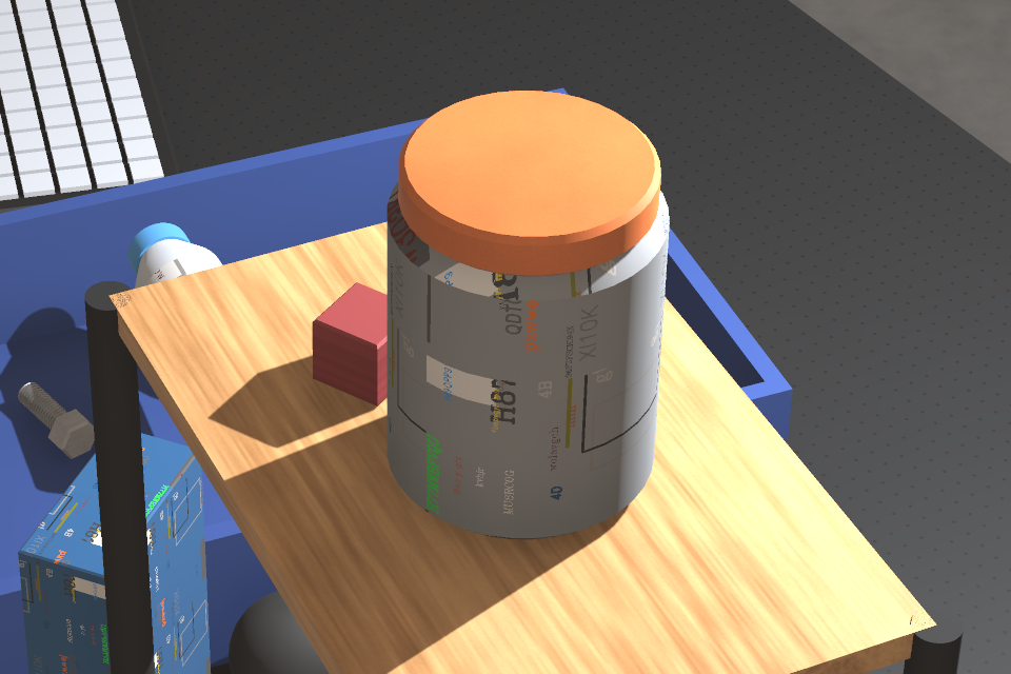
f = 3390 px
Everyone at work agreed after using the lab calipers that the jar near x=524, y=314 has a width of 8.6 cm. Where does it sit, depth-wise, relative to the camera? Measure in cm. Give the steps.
Real size = 8.6 cm (as stated)
Edge pixels: (387, 314), (662, 314)
Apparent size = 662 - 387 = 275 px
Distance from the camera = focal length · real size / apparent size = 3390 · 8.6 / 275 = 106.0 cm
